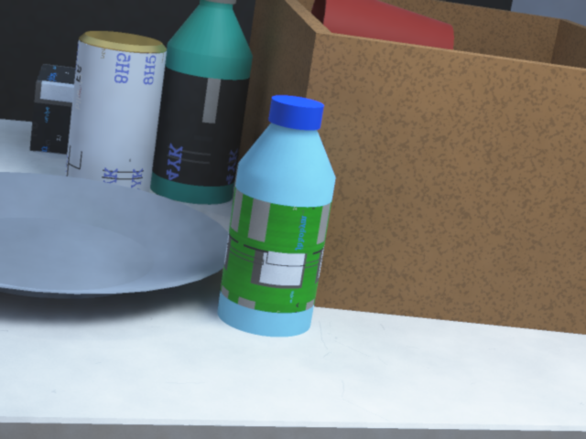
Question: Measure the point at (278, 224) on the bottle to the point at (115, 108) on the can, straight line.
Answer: 251mm.

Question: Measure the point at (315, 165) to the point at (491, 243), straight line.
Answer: 144mm.

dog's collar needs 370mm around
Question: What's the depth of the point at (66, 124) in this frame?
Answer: 965mm.

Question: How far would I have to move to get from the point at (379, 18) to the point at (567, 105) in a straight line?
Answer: 249mm.

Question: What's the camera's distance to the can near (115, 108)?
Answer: 830mm.

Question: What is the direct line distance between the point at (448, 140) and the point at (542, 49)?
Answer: 433mm.

